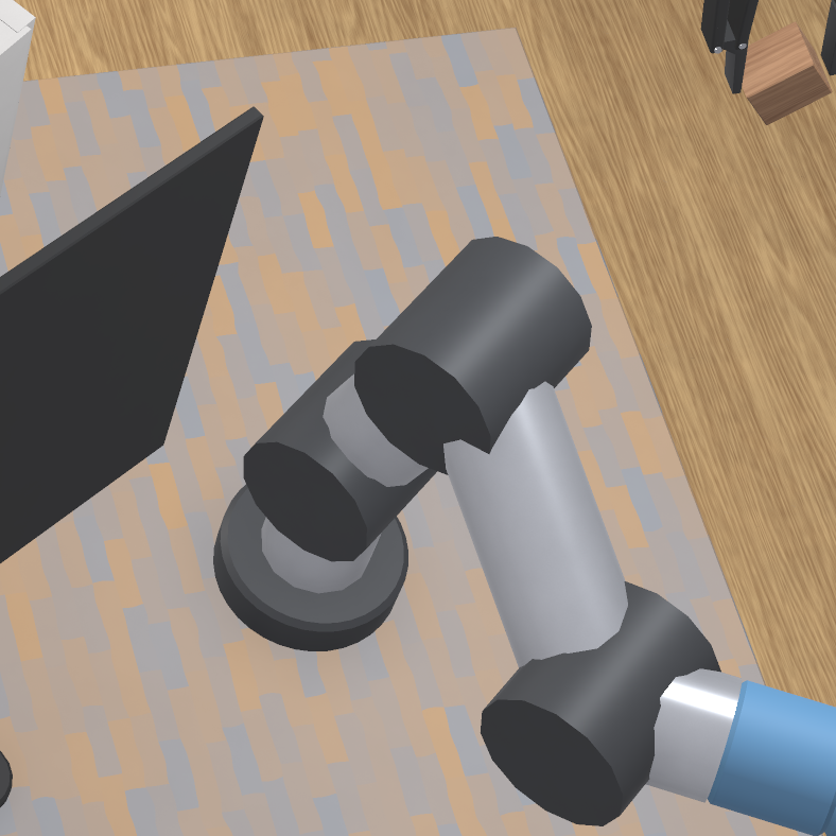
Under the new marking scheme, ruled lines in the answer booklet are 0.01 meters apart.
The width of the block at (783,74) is 0.05 meters.
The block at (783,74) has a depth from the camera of 1.95 meters.
